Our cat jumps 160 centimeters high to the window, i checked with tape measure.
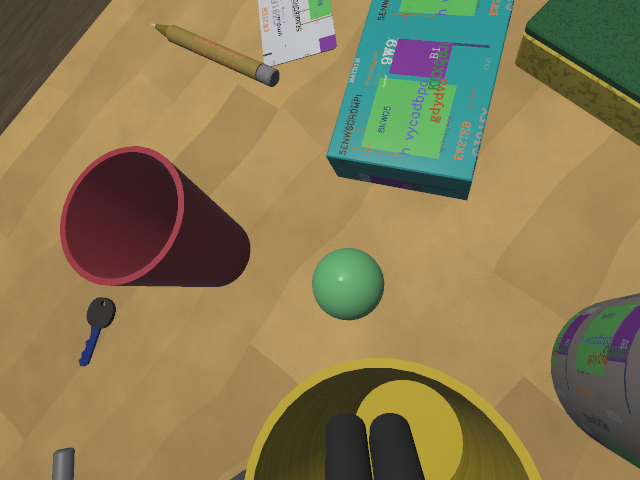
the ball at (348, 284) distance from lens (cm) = 21.2
